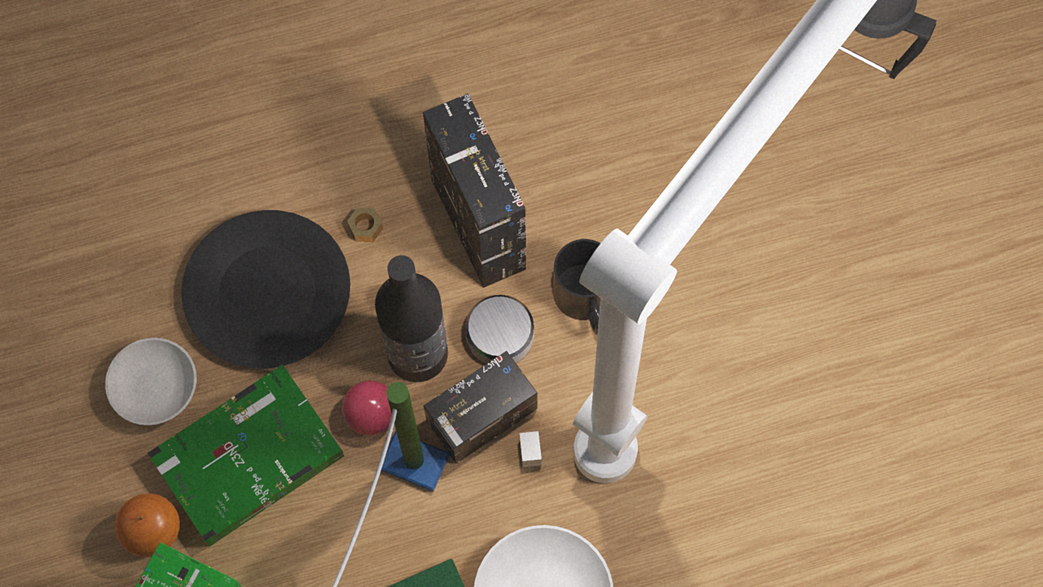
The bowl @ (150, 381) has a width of 0.11 metres.
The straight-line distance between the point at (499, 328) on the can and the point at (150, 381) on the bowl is 0.44 metres.
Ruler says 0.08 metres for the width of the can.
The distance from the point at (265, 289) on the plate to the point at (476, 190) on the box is 0.33 metres.
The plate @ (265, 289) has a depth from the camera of 2.14 metres.
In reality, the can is 0.08 metres wide.
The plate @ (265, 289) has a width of 0.2 metres.
